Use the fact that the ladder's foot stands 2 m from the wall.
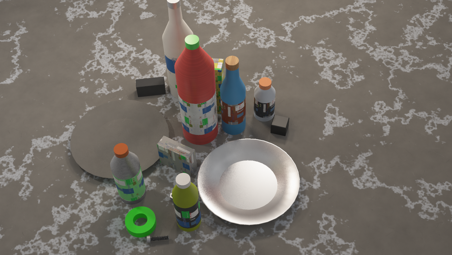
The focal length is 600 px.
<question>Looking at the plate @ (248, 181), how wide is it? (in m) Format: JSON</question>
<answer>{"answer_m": 0.23}</answer>
